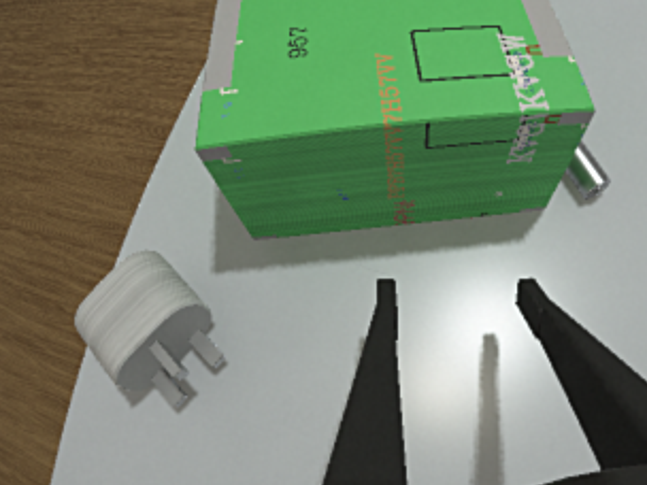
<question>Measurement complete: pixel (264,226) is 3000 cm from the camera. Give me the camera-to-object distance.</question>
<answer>I think there's been a mix-up: it looks like 20.2 cm, not 3000 cm.</answer>
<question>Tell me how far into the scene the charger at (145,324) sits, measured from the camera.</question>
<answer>Roughly 17 cm</answer>
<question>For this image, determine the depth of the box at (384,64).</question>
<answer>Roughly 15.2 cm</answer>
